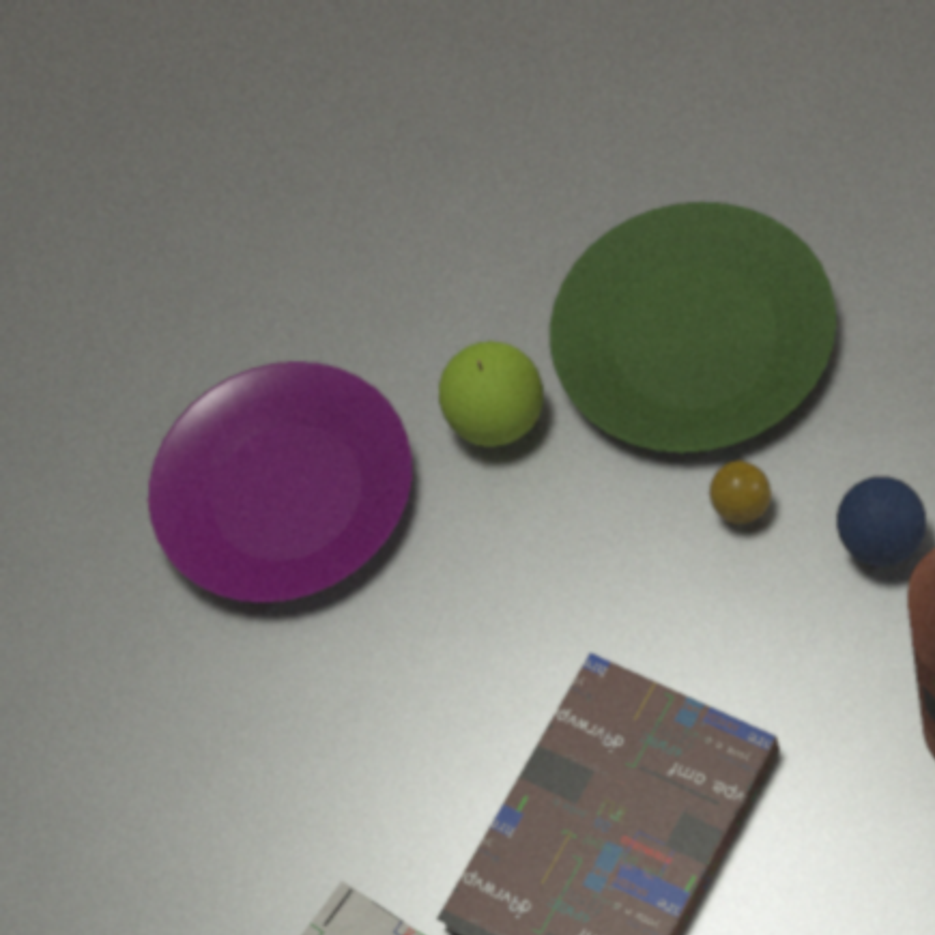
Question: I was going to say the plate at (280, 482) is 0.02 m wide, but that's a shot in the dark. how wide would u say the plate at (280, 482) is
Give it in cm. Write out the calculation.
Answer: Distance ≈ 175.1 cm
Edge pixels: (149, 481), (409, 481)
Apparent size = 409 - 149 = 260 px
Focal length ≈ 2680 px
Real size = distance · apparent size / focal length = 175.1 · 260 / 2680 = 17.0 cm
